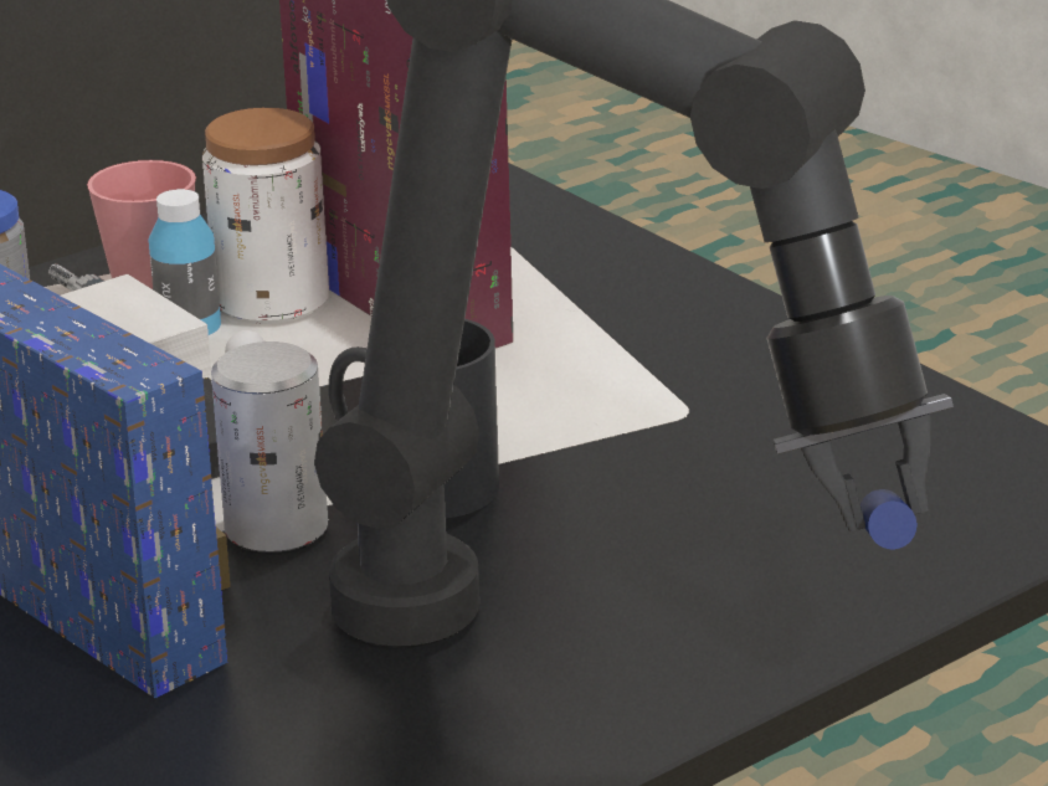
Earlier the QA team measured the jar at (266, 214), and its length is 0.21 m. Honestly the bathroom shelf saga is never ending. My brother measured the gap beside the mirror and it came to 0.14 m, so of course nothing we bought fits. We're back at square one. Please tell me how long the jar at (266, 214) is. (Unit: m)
0.21 m
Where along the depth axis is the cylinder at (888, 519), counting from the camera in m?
1.87 m
